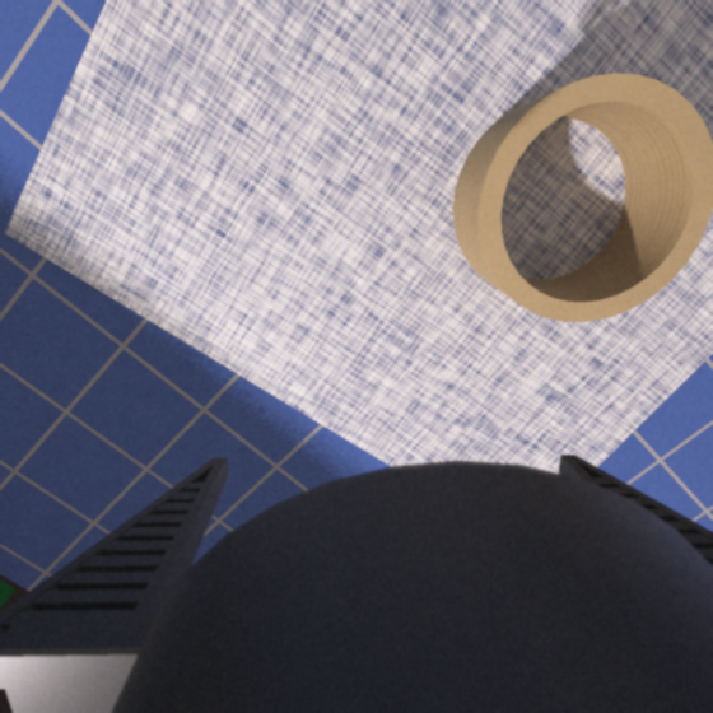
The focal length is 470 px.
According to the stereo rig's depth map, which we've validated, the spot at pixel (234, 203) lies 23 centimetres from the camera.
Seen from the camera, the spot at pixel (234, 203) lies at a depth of 23 centimetres.
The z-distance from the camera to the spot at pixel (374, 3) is 20 centimetres.
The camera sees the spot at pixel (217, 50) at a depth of 21 centimetres.
